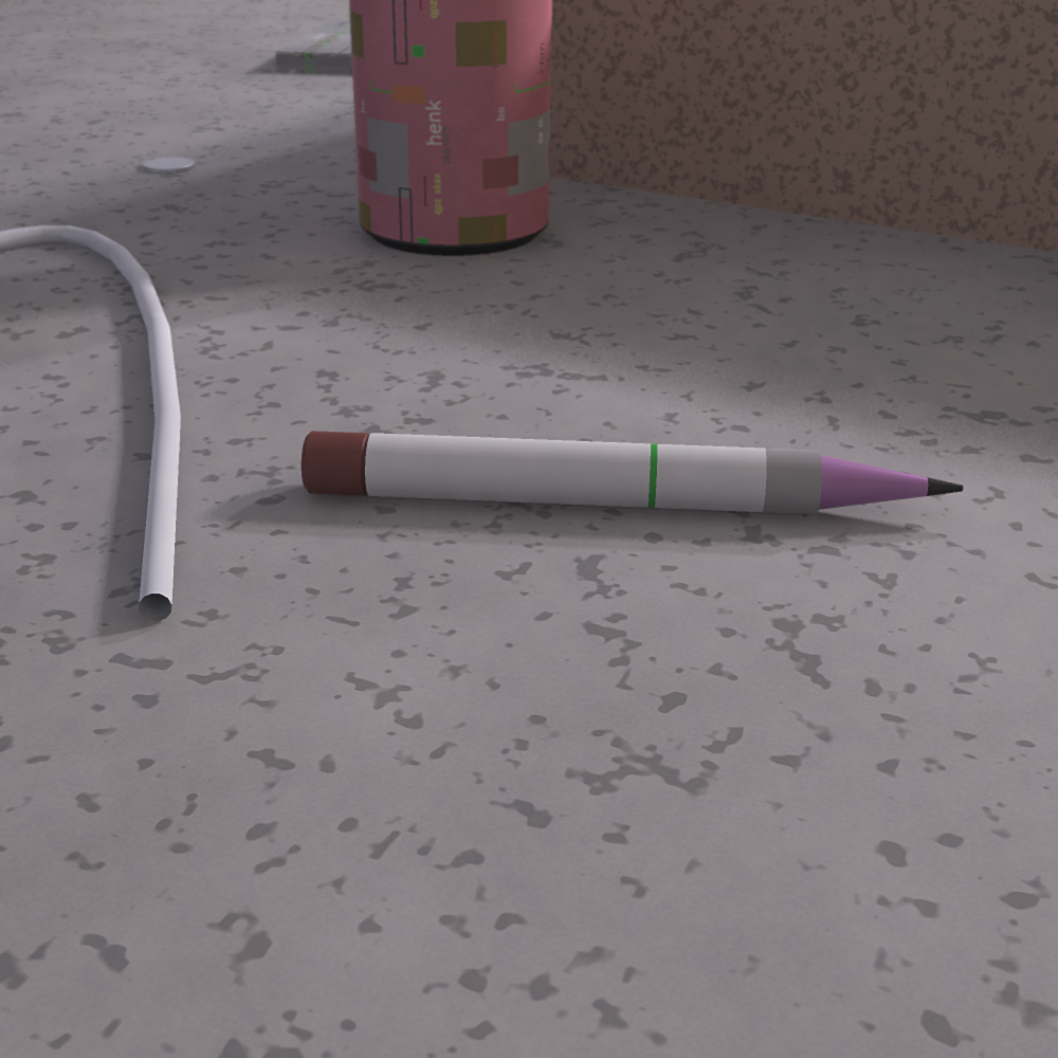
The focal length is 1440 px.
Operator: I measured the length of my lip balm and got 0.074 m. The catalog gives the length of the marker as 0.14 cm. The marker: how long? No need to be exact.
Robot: Roughly 0.14 m. The 0.14 cm figure must have the wrong number or unit.
